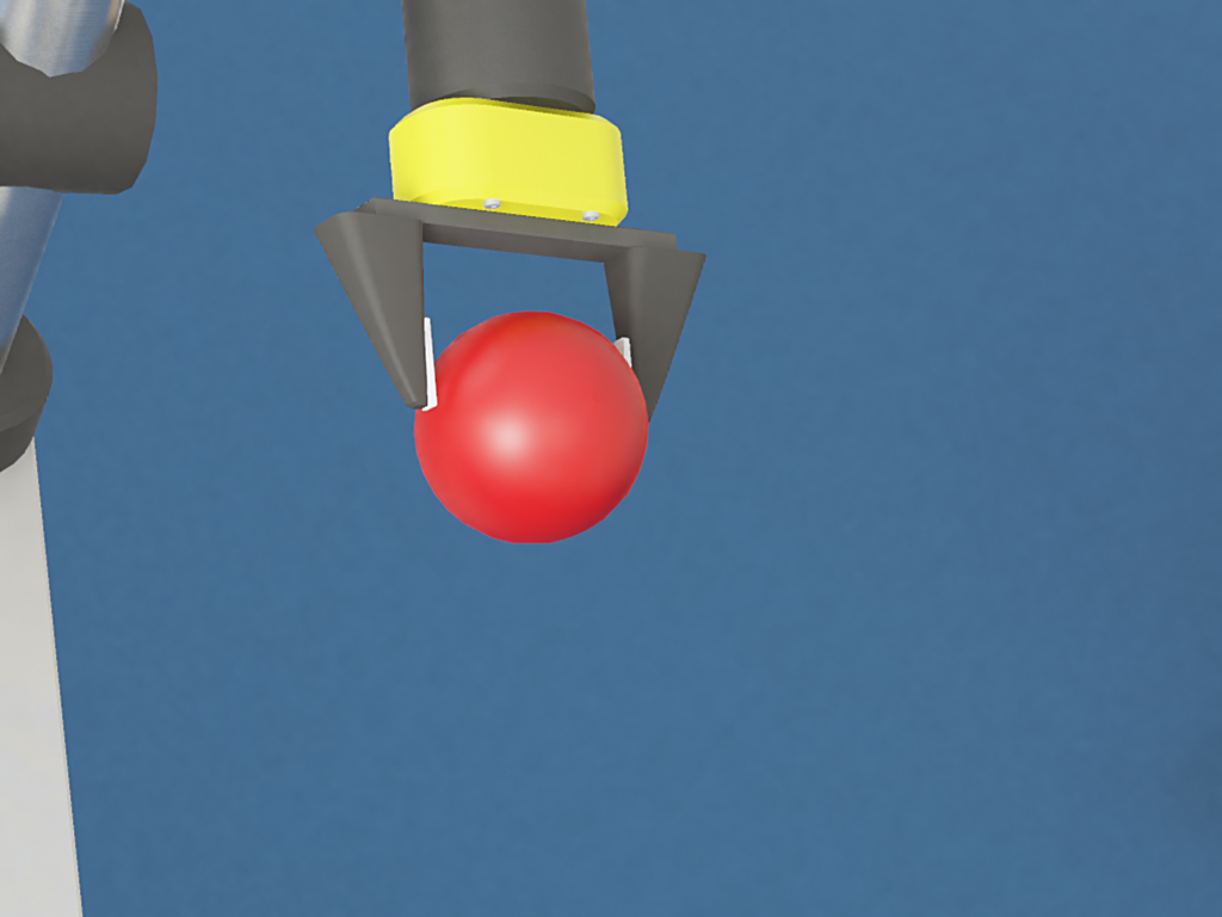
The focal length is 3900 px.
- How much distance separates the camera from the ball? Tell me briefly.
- Somewhere near 1081mm.
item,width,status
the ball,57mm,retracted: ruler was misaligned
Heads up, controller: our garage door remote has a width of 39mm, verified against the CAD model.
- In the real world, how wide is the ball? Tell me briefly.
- Looks like 61mm.
